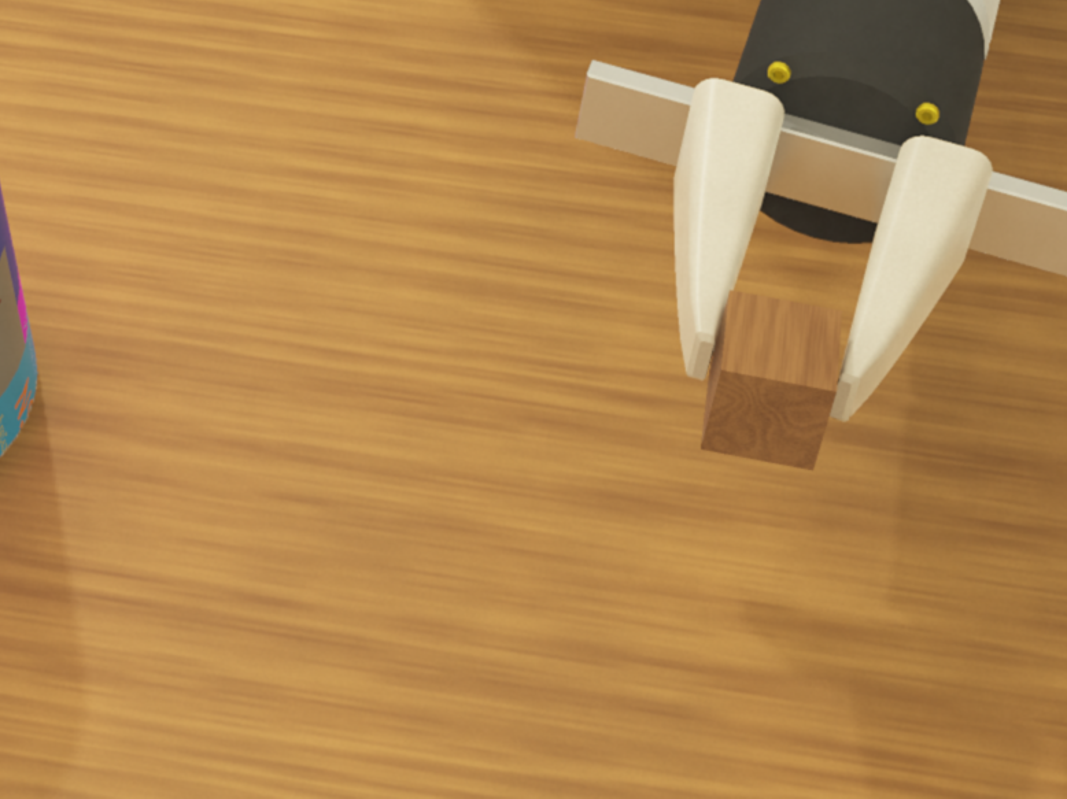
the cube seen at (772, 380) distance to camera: 22.9 in
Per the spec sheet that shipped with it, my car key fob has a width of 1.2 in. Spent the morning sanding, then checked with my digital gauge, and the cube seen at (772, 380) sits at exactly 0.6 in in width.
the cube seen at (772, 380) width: 0.6 in
